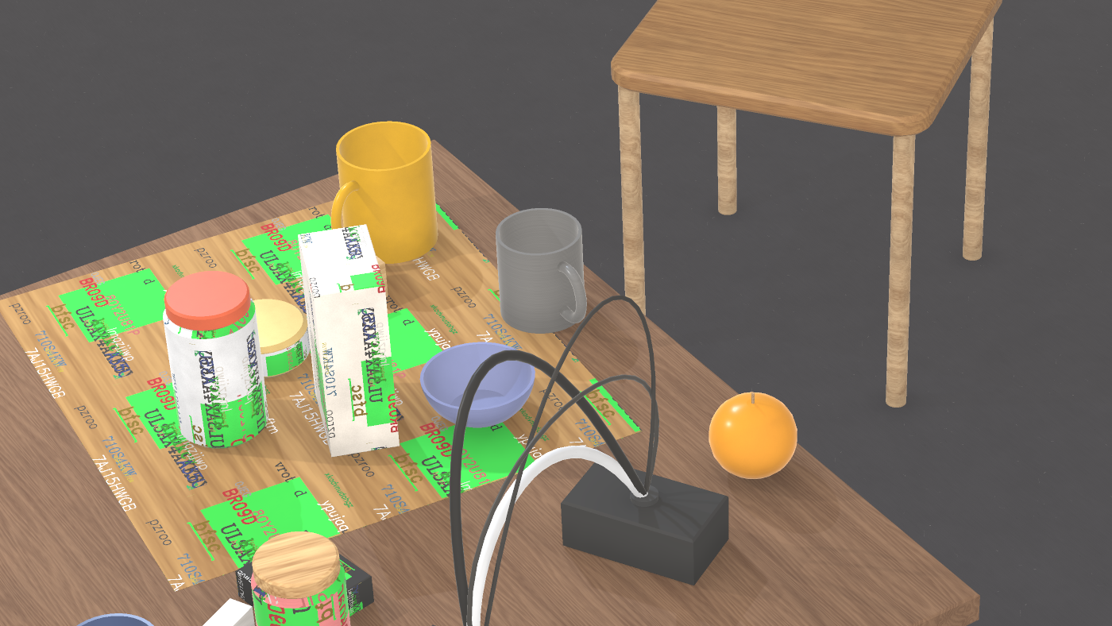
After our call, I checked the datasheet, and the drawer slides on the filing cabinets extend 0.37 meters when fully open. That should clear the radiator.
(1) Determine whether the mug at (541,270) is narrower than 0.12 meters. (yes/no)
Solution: yes
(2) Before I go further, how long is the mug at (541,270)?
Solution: I'd put the mug at (541,270) at 0.12 meters.
